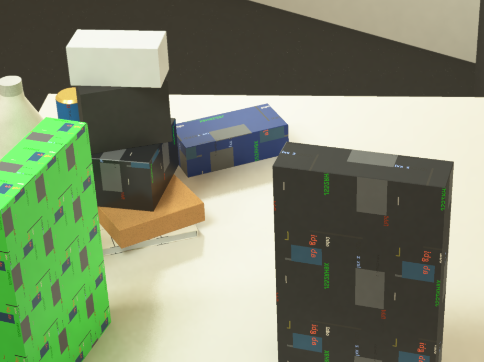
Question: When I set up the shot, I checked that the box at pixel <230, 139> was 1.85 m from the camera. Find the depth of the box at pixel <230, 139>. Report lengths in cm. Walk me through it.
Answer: Depth = 185.0 cm (as stated)
Answer: 185.0 cm
